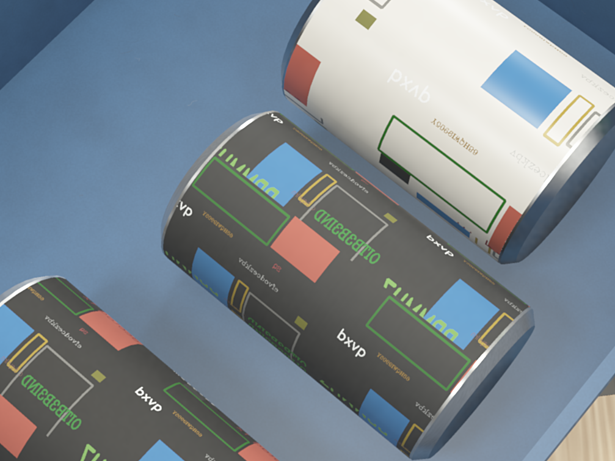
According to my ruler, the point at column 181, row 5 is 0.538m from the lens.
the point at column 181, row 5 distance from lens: 0.538m.
